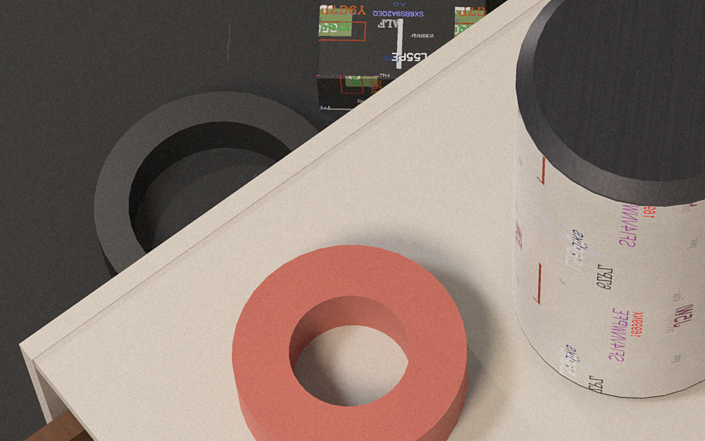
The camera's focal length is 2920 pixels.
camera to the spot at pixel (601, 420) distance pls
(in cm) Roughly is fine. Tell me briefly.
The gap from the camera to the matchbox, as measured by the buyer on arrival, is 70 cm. The camera sees the spot at pixel (601, 420) at a depth of 78 cm.
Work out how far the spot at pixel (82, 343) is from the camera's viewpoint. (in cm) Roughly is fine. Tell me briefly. The camera sees the spot at pixel (82, 343) at a depth of 80 cm.
